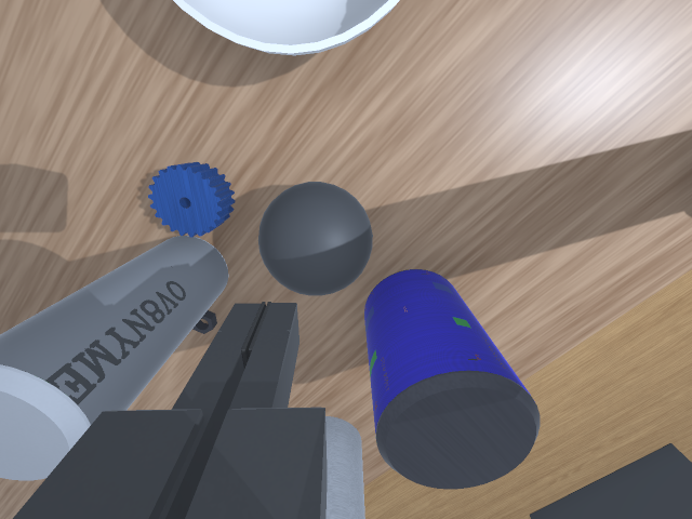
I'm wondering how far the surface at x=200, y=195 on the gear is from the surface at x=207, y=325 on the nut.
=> 11.2 centimeters
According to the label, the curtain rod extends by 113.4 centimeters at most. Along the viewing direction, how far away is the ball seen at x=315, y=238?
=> 14.2 centimeters
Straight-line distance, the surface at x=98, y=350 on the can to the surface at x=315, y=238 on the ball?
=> 9.5 centimeters
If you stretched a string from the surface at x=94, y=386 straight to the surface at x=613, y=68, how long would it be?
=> 29.6 centimeters
